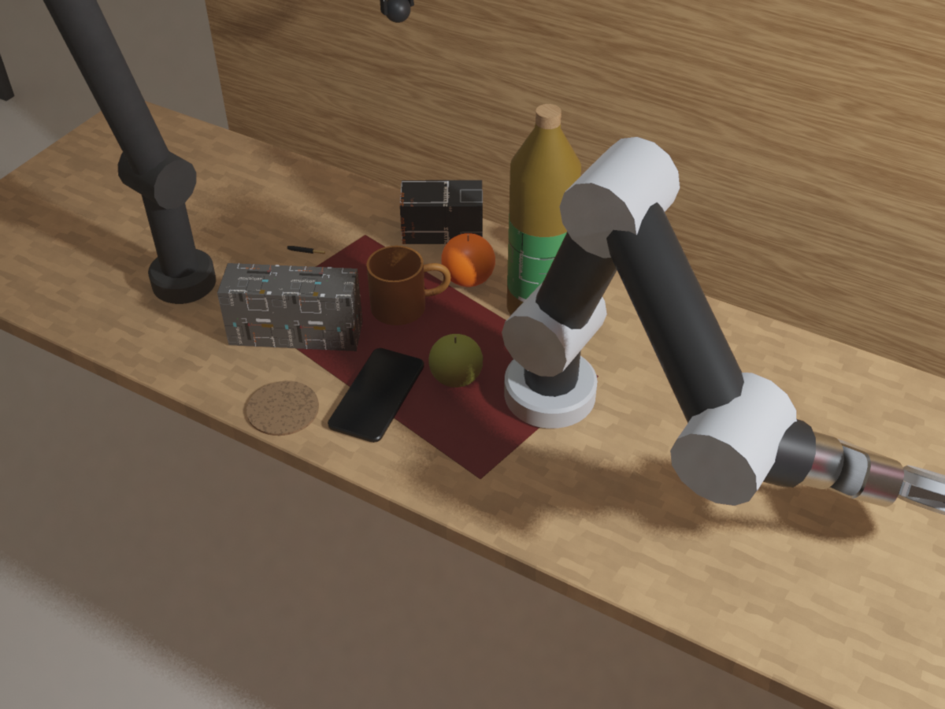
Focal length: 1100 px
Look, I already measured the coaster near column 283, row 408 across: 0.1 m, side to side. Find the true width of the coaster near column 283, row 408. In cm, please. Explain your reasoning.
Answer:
Physical size ≈ 10.0 cm (as stated)
There's nothing to calculate: the width is 10.0 cm.
